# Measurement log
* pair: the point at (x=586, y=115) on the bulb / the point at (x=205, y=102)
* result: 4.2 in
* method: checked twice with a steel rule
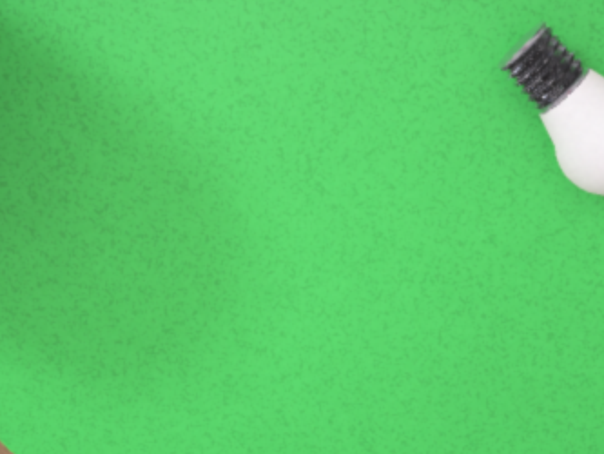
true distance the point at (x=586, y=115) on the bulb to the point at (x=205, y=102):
4.2 in
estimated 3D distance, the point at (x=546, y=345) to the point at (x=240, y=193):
4.1 in
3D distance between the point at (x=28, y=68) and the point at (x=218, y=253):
2.9 in
